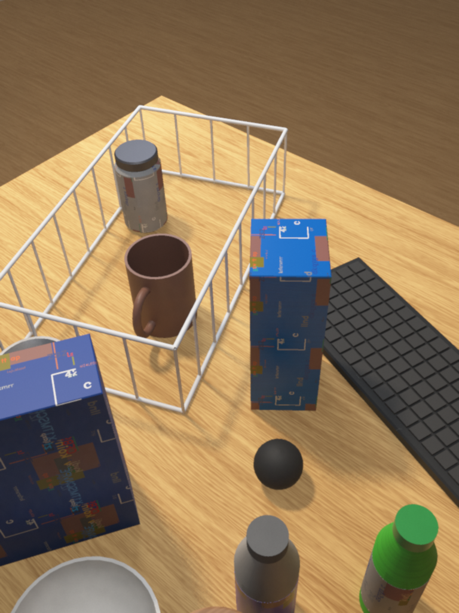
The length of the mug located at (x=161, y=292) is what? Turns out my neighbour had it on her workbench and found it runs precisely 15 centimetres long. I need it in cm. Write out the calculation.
True span = 15.0 cm, as given
So the length is 15.0 cm.
